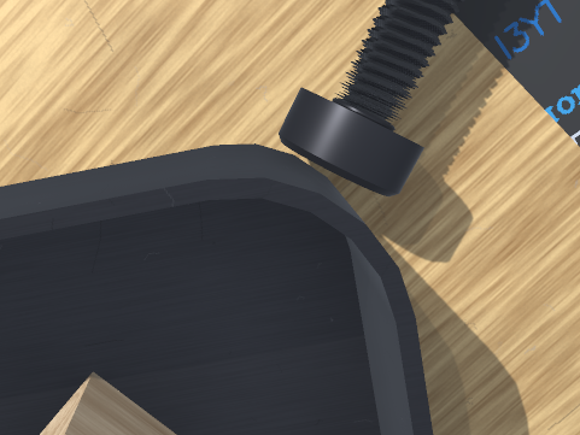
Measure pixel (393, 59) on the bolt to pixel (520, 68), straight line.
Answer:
5.2 centimetres.
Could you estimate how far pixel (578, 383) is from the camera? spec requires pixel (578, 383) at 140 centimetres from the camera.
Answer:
24.2 centimetres.
